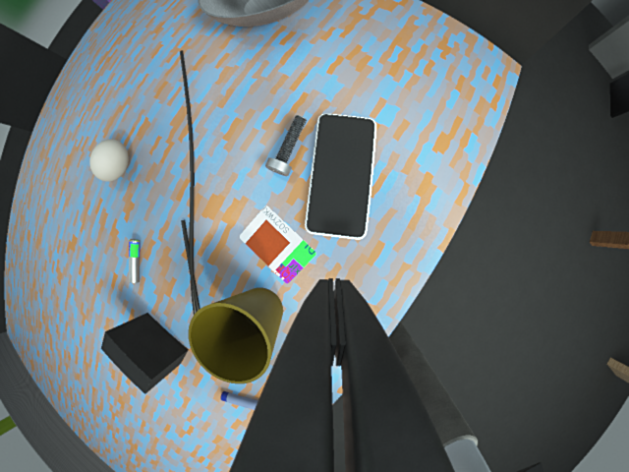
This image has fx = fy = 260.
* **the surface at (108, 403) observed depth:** 36.1 cm
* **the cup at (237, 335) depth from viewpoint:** 27.9 cm
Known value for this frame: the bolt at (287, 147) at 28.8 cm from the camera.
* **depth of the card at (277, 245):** 31.2 cm
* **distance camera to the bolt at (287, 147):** 28.8 cm
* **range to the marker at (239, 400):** 31.2 cm
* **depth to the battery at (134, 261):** 31.7 cm
